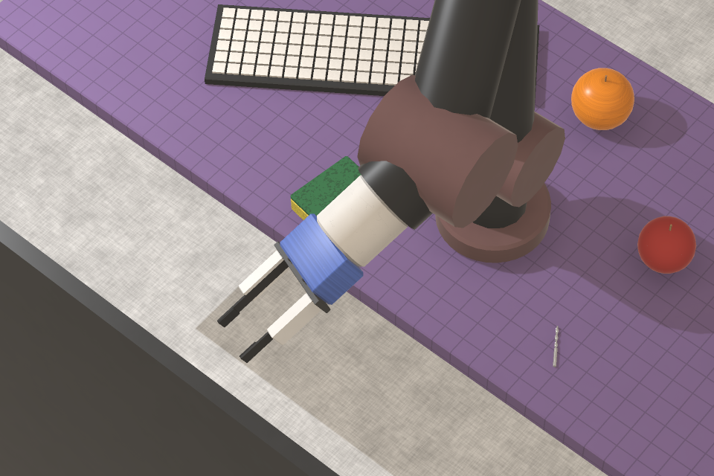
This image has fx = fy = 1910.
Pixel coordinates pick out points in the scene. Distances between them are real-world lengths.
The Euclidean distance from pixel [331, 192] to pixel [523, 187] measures 1 foot.
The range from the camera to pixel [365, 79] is 8 feet.
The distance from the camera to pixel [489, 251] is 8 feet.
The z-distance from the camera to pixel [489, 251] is 8 feet.
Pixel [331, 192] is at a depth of 8 feet.
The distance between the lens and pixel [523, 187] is 8 feet.
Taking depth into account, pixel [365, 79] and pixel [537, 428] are 3 feet apart.
